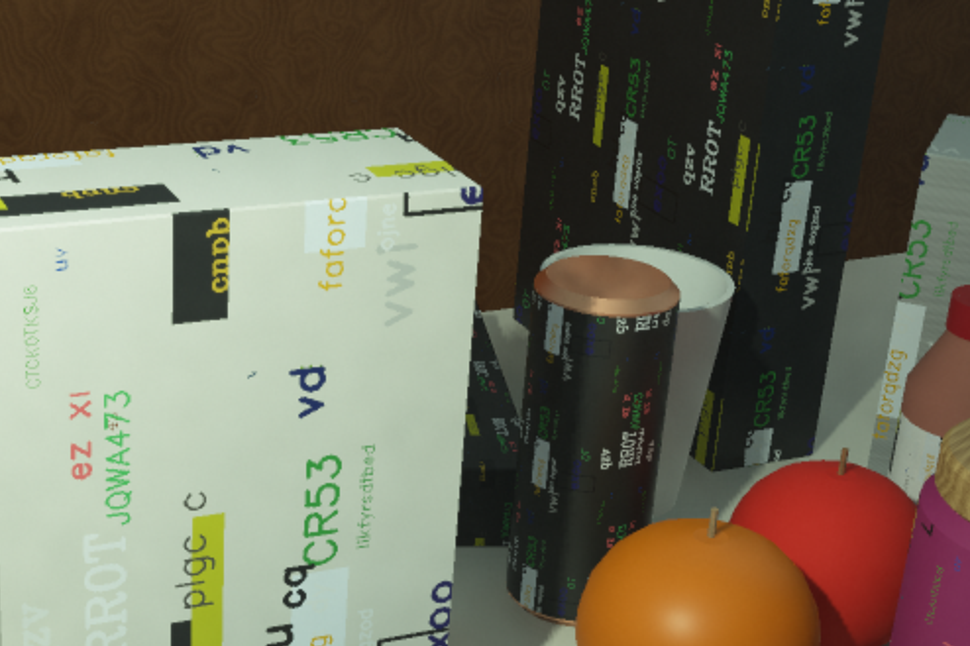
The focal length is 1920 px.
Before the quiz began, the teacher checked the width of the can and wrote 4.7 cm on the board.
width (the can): 4.7 cm.
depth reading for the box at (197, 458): 50.6 cm.
